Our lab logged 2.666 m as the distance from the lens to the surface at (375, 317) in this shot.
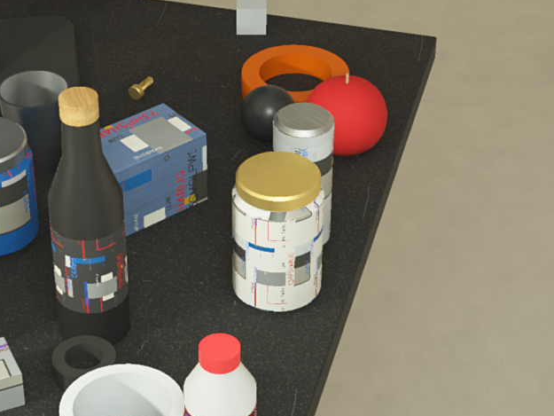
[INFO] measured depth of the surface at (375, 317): 2.666 m
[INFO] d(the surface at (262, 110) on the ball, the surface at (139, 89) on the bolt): 0.159 m
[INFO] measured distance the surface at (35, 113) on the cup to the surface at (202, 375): 0.43 m
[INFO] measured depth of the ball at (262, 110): 1.555 m
